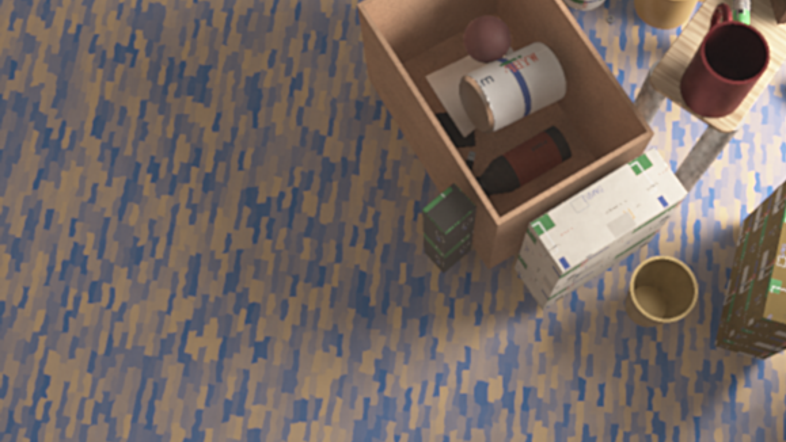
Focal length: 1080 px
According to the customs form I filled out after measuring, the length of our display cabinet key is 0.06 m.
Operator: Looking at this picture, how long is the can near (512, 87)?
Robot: 0.13 m
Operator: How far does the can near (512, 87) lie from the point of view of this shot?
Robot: 1.23 m
